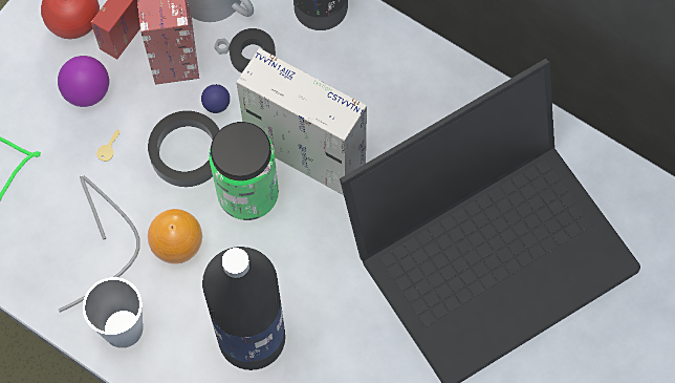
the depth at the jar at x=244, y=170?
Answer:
About 200 centimeters.
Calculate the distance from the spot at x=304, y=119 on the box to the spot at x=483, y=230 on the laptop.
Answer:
About 30 centimeters.
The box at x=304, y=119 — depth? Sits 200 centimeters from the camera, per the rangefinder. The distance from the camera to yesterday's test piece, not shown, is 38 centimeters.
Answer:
200 centimeters.
